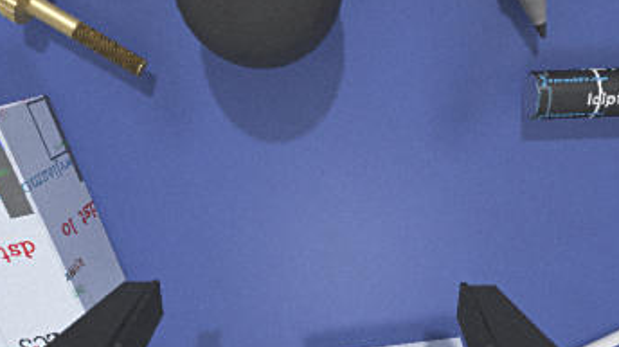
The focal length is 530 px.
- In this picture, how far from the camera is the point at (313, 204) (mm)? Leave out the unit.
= 177
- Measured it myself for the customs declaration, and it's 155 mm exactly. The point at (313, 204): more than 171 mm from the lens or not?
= no
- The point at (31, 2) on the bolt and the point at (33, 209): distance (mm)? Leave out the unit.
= 50
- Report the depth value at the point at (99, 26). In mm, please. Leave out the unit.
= 143
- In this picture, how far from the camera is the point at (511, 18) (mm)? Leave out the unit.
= 135
